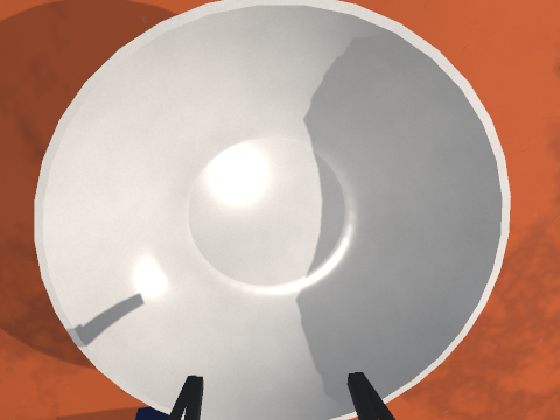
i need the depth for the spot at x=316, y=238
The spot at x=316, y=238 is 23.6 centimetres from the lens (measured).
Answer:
No need to estimate: it's 23.6 centimetres.
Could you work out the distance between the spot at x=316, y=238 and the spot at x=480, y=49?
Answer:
13 centimetres
